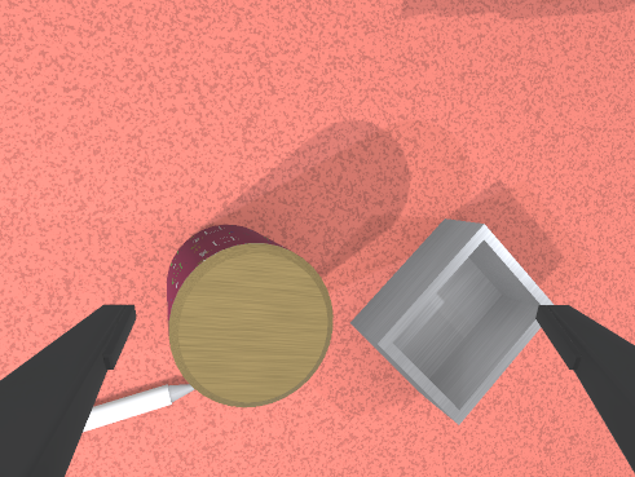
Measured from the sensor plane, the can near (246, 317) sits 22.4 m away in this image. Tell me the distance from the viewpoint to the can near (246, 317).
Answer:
That 22.4 m doesn't fit this picture. I'd estimate 22.4 centimetres.
